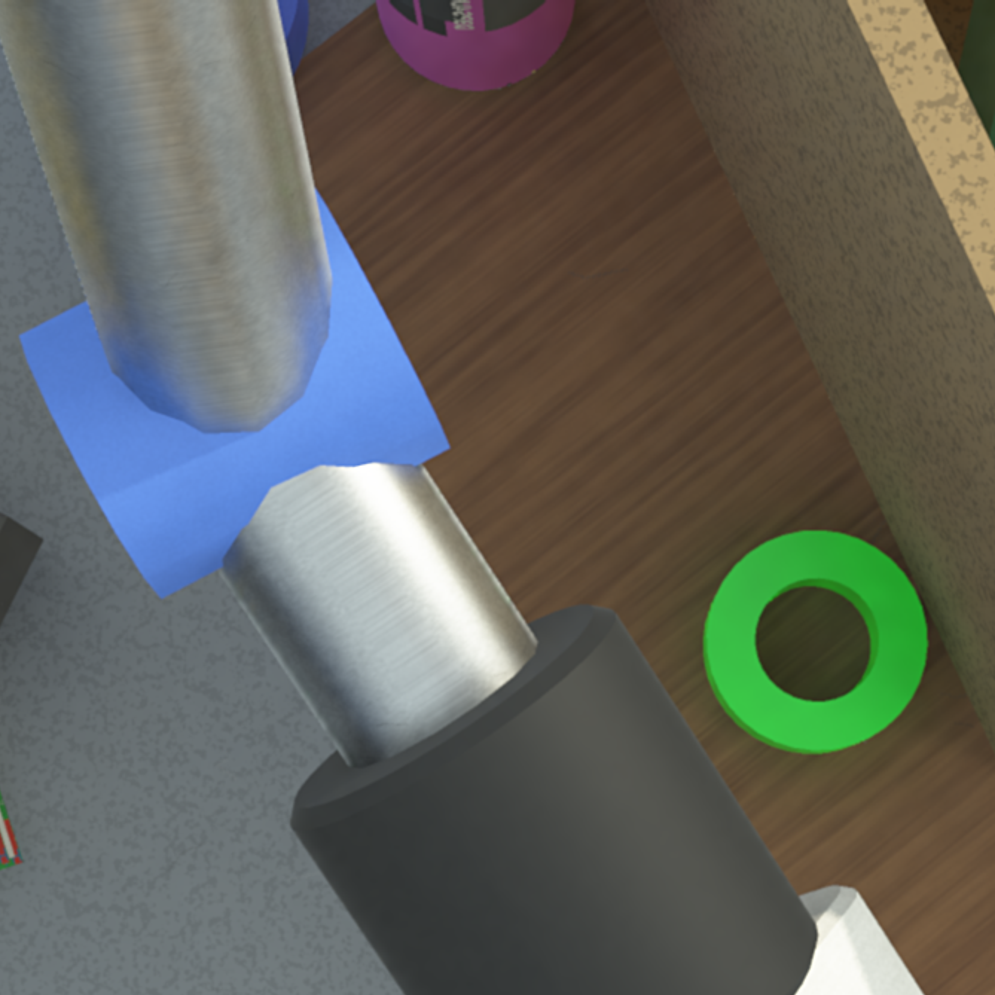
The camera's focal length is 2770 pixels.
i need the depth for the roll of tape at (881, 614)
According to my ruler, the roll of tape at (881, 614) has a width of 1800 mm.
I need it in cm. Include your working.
1800 mm can't be right, so I'll go by the picture.
Real span ≈ 5.7 cm
Opposite edges: (704, 642), (925, 642)
Apparent span = 925 − 704 = 221 px
Distance from the camera = focal length × real span / apparent span = 2770 × 5.7 / 221 = 71.4 cm
